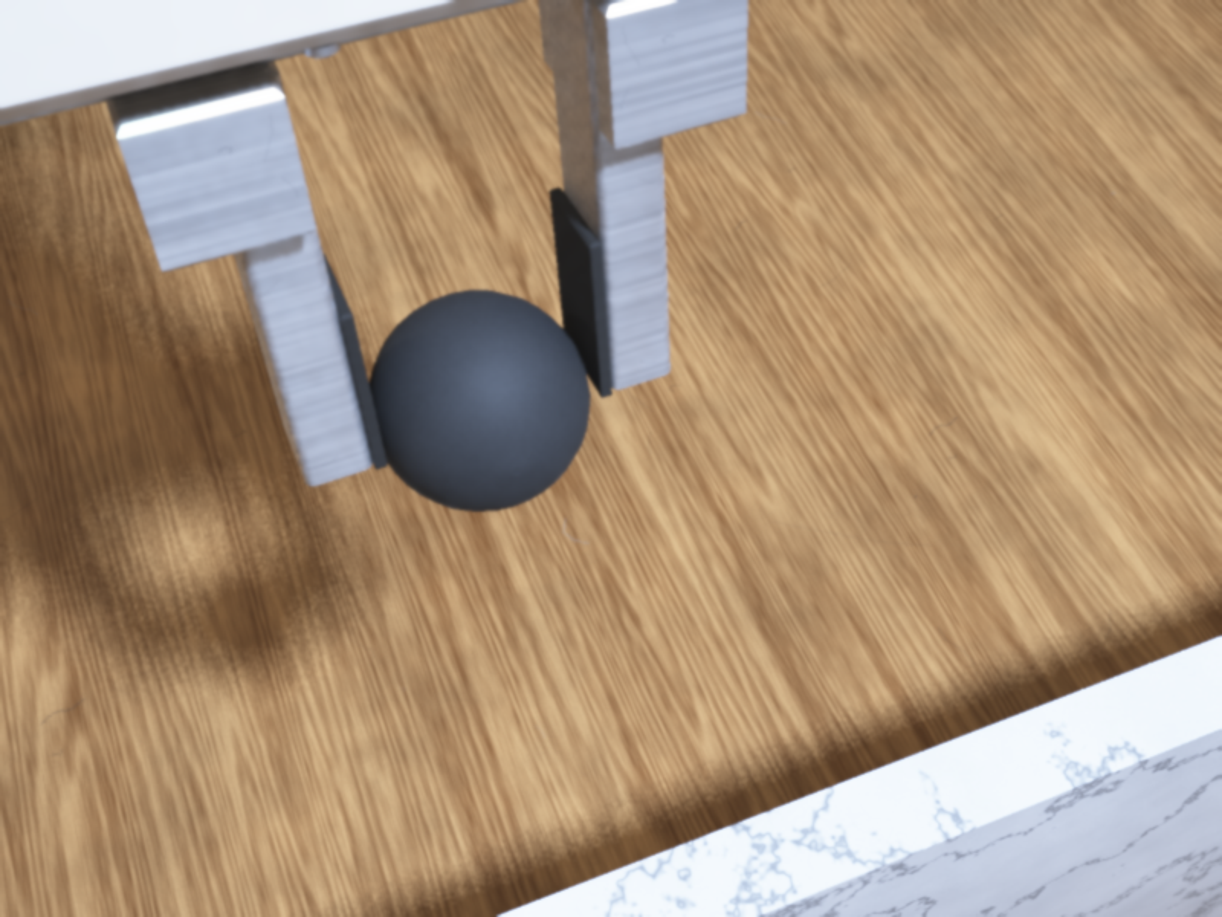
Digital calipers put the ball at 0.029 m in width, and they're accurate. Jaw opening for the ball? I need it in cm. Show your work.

Actual size ≈ 2.9 cm (as stated)
Answer: 2.9 cm
